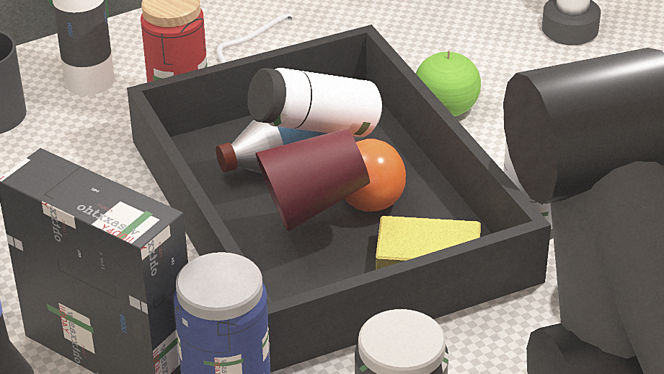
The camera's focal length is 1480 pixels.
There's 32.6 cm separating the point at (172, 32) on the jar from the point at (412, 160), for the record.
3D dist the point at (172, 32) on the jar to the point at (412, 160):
32.6 cm
